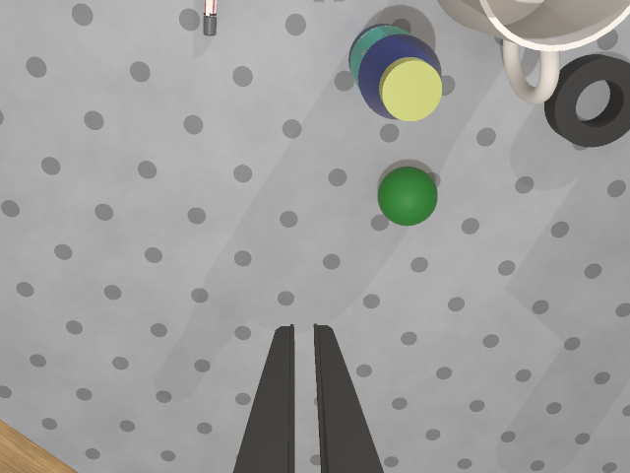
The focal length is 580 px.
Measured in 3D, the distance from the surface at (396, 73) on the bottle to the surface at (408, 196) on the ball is 12.5 cm.
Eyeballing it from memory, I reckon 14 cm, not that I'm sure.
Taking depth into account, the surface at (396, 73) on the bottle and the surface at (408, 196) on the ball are 12.5 cm apart.
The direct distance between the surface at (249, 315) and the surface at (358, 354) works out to 10.1 cm.
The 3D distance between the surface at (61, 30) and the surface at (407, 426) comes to 43.1 cm.
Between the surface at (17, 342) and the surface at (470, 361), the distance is 39 cm.
